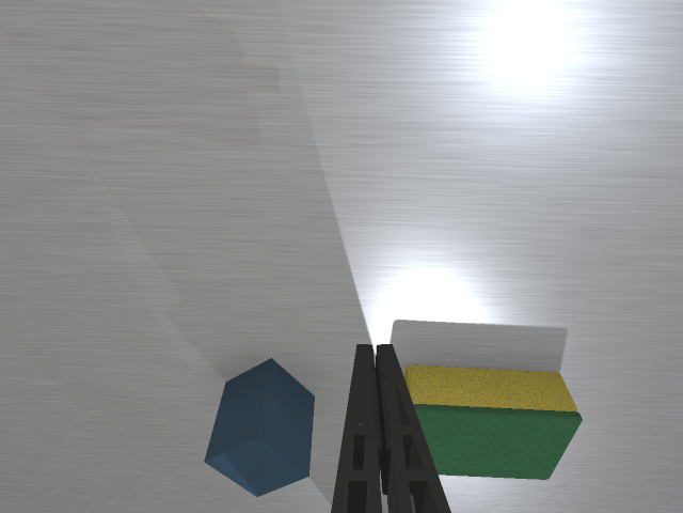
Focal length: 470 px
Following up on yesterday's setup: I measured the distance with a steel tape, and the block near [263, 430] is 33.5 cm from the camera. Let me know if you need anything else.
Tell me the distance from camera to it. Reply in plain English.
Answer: Depth: 33.5 cm.
